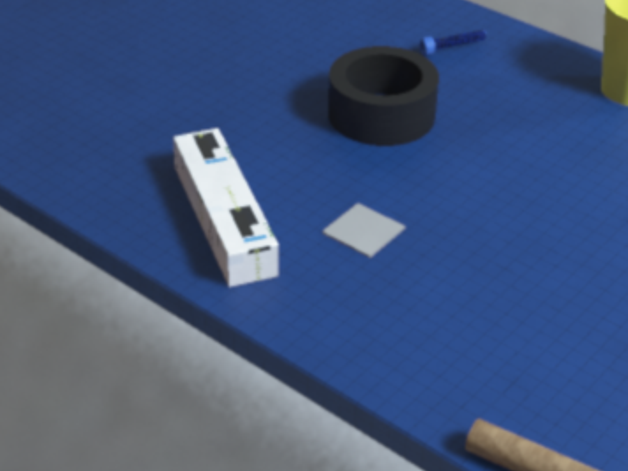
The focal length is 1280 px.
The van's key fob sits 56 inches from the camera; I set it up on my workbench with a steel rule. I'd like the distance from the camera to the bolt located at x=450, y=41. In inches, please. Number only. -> 54
